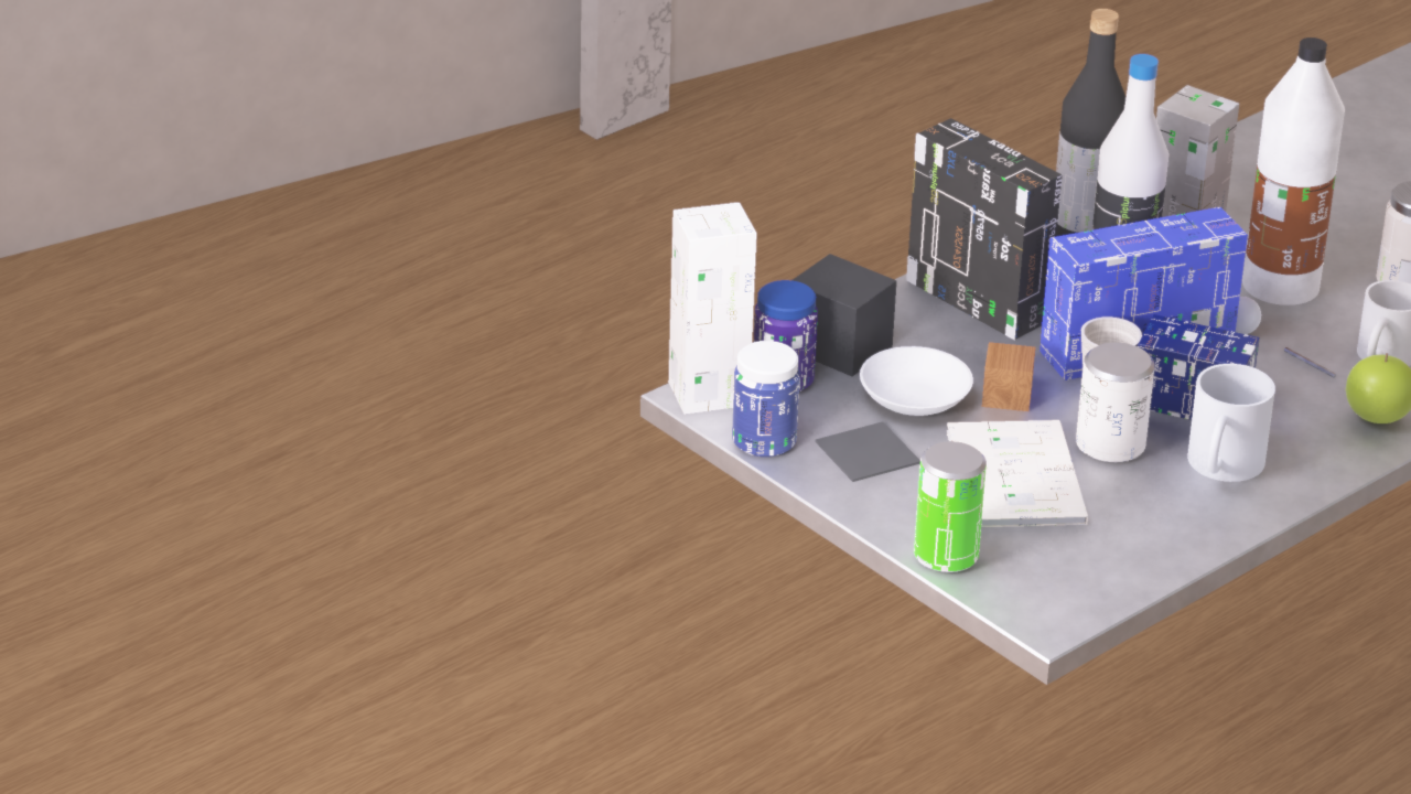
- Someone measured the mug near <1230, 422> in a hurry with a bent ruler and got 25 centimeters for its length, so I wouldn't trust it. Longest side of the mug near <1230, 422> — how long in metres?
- Roughly 0.13 meters
